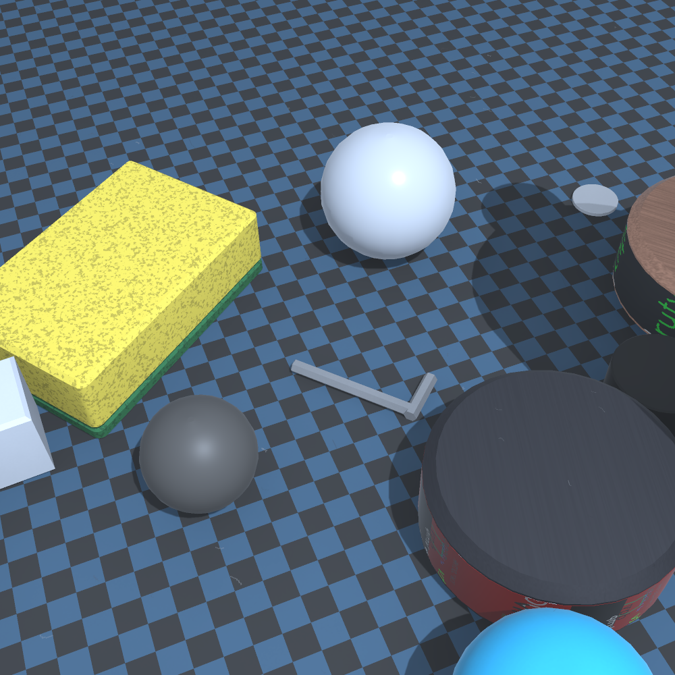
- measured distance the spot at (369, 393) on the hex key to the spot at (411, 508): 4.9 cm.
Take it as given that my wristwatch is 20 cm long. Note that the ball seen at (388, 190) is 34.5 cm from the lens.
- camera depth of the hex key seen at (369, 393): 33.4 cm.
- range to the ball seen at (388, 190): 34.5 cm.
